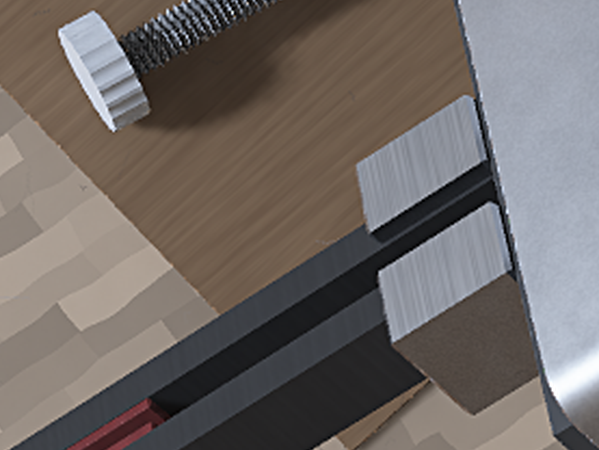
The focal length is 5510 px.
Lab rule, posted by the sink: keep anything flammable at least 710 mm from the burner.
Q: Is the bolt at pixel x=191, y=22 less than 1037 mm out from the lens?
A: no
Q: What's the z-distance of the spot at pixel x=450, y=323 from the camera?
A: approx. 995 mm
